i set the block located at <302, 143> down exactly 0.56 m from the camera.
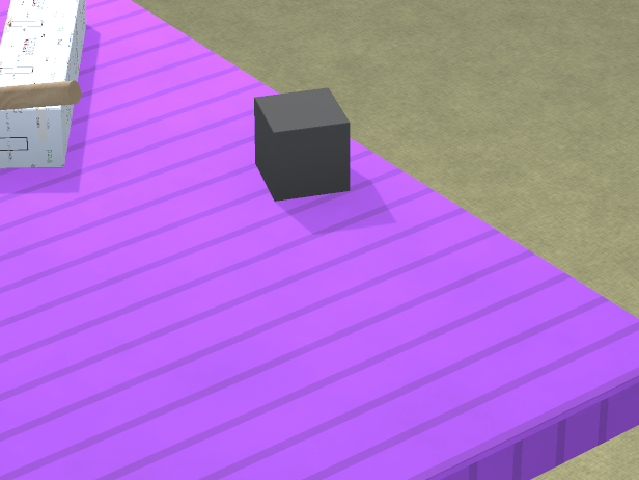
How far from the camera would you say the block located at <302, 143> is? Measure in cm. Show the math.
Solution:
Depth = 56.0 cm (from the question)
So the depth is 56.0 cm.
